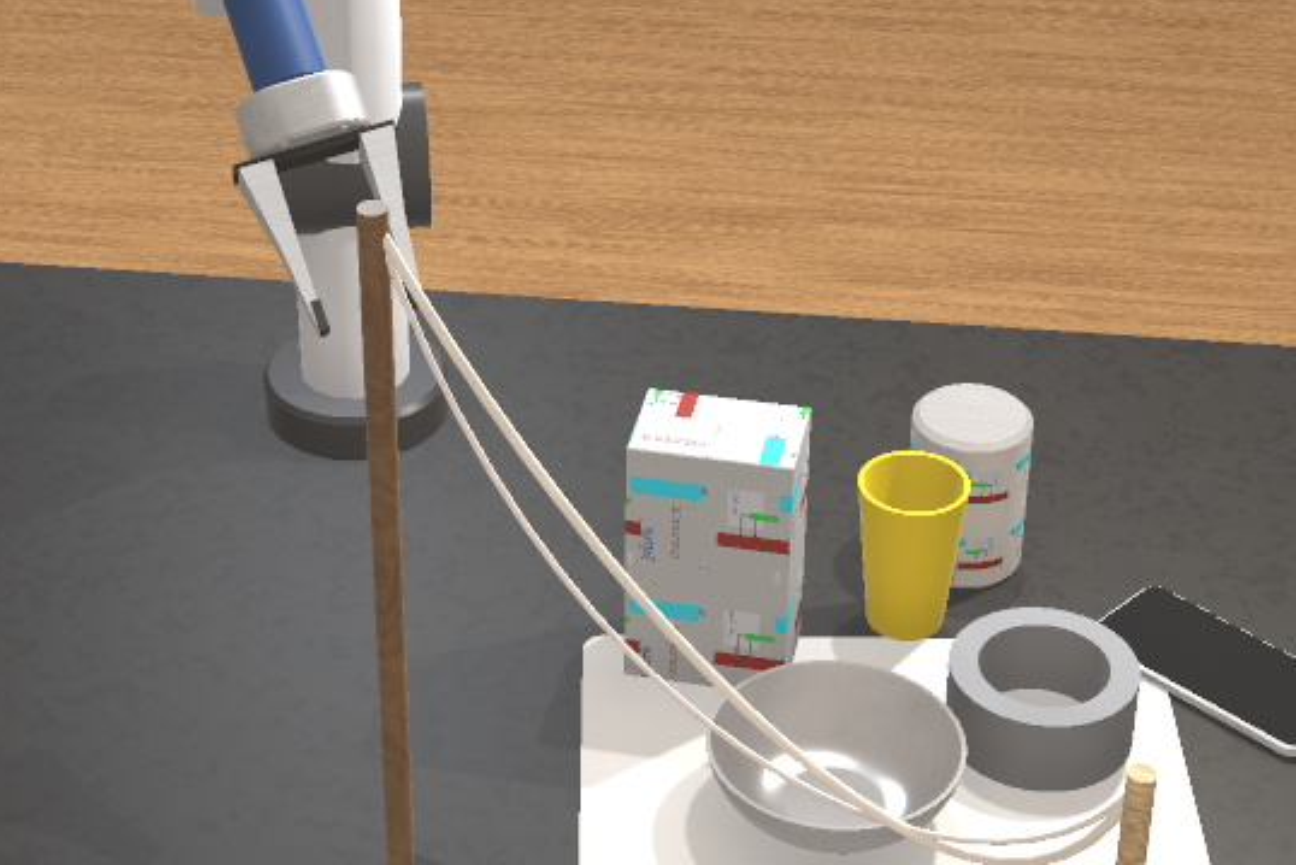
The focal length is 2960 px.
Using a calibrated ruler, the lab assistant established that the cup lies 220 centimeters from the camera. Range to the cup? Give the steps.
Distance from the camera = 220.0 cm, as given
No estimate is needed, so the answer is 220.0 cm.
